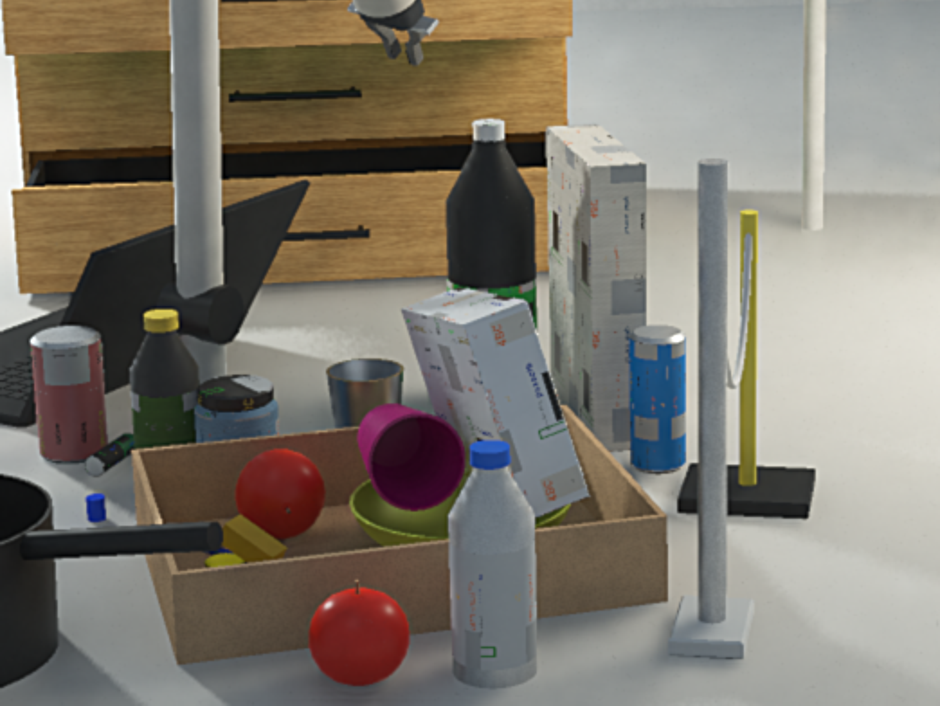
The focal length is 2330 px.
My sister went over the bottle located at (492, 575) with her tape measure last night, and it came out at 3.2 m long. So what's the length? About 0.19 m, going by the photo. Is 3.2 m a typo?
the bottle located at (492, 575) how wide 0.06 m
